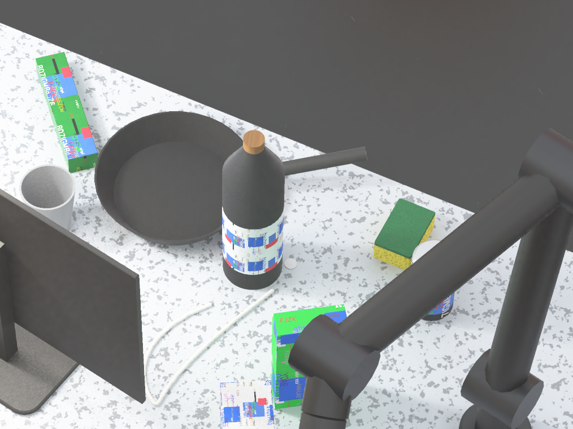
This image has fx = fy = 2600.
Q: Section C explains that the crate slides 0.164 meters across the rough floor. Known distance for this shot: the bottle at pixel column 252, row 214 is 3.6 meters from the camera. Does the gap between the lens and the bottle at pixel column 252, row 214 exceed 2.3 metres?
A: yes
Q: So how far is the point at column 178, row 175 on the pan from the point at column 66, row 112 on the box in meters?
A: 0.19 metres
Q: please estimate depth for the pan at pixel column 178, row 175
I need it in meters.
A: 3.87 metres
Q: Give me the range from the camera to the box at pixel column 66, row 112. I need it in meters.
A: 3.89 metres
